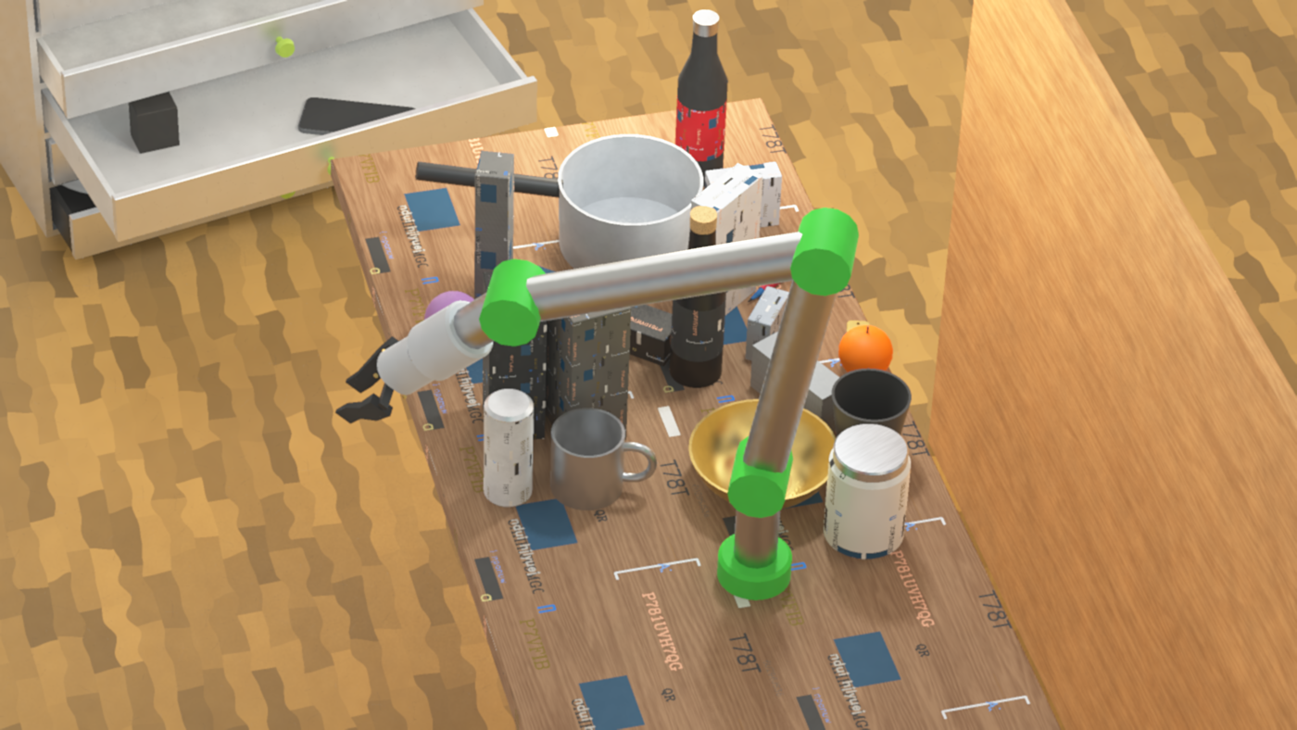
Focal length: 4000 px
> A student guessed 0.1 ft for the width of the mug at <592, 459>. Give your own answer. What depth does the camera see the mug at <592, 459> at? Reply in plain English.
Somewhere near 14.3 ft.
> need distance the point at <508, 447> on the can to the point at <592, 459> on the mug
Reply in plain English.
0.3 ft
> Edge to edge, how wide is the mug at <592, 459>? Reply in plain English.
Probably around 0.4 ft.
